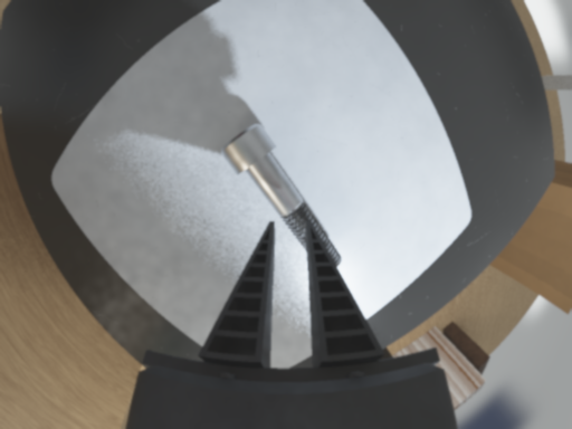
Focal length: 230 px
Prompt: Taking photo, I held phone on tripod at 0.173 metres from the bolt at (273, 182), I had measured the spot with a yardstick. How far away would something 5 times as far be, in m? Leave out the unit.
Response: 0.865

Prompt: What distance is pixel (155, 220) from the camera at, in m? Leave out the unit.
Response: 0.197

